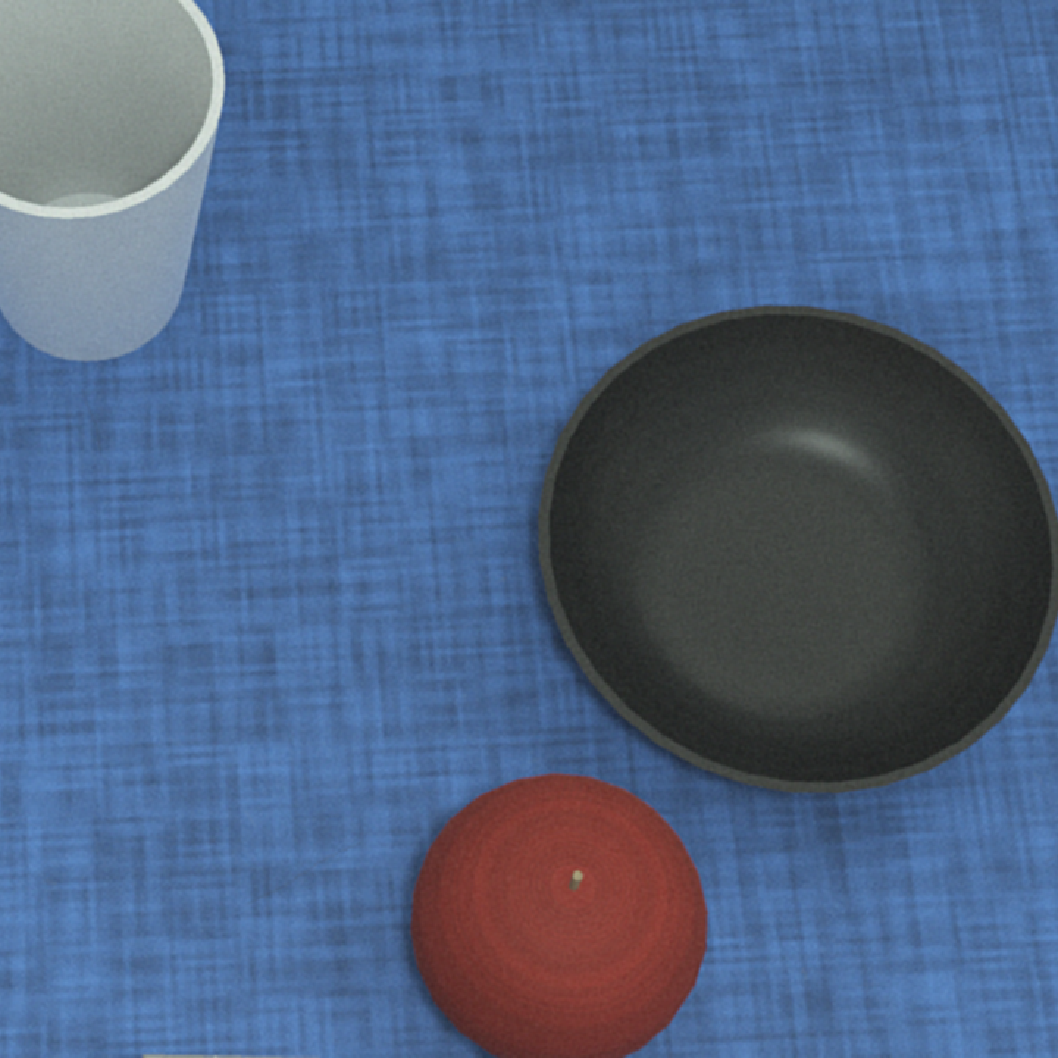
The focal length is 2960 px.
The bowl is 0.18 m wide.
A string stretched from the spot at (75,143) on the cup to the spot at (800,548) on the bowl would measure 0.3 m.
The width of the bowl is 0.18 m.
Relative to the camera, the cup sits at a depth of 1.077 m.
